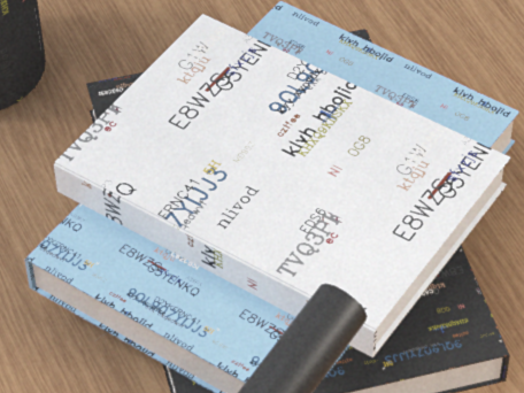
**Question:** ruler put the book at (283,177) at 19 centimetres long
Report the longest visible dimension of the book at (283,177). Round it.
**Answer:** 19 centimetres

